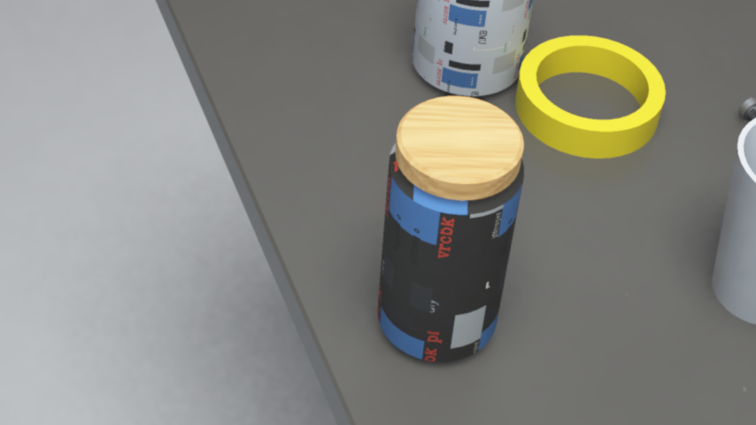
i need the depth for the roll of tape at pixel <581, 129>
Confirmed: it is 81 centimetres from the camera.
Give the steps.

Distance from the camera = 81.0 cm (given)
Answer: 81.0 cm
